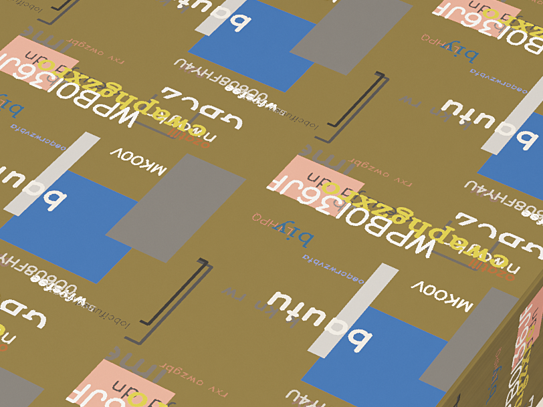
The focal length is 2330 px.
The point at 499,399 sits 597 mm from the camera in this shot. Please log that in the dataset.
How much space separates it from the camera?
597 mm
